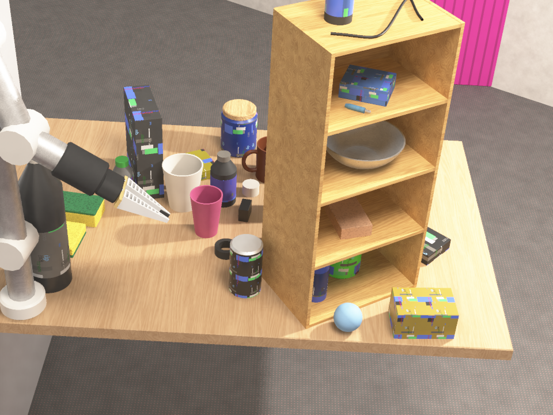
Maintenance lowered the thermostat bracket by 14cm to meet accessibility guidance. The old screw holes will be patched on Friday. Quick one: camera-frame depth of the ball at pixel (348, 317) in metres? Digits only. 1.8
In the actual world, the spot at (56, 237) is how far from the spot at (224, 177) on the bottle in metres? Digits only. 0.44
